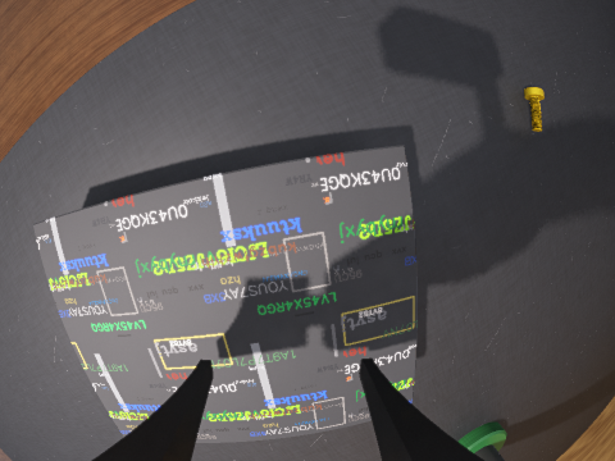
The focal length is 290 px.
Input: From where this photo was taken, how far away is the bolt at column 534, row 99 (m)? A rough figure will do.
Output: approximately 0.17 m
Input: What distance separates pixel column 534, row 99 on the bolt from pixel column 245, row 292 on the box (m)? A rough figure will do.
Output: approximately 0.26 m
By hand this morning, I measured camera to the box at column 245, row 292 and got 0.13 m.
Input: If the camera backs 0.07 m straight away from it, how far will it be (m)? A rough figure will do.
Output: 0.2 m
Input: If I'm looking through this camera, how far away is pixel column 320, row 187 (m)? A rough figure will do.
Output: approximately 0.13 m
